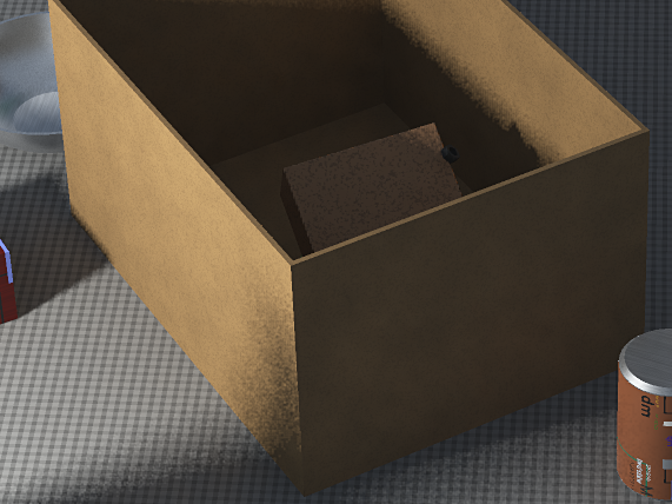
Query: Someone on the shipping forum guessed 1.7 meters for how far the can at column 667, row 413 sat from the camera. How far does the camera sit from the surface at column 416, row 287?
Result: 2.41 meters
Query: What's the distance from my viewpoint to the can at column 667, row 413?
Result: 2.39 meters
